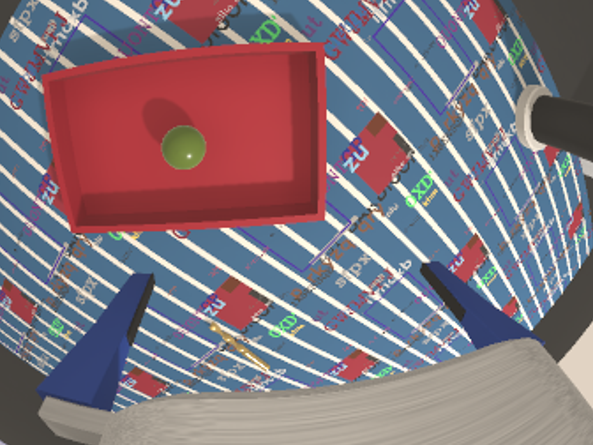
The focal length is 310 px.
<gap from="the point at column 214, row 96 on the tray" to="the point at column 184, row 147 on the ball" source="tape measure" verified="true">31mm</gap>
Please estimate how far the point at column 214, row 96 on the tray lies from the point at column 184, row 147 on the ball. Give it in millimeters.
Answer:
31
